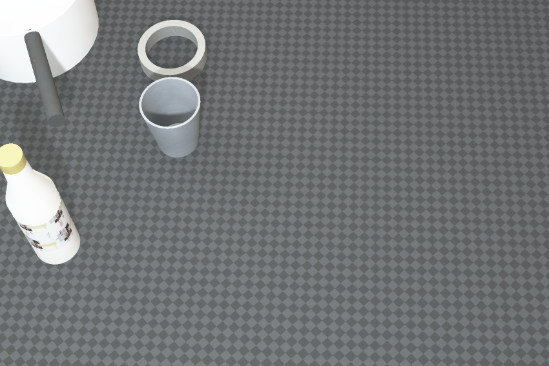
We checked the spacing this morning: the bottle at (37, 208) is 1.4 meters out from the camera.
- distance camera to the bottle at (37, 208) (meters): 1.4
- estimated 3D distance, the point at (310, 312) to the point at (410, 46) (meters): 0.556
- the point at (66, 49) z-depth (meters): 1.701
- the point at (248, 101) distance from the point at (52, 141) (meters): 0.359
